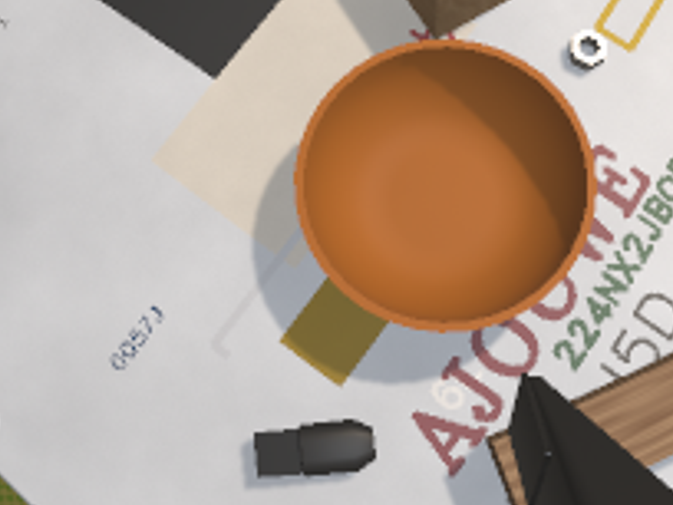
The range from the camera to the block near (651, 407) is 230 mm.
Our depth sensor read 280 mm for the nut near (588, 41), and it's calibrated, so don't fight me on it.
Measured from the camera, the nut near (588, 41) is 280 mm away.
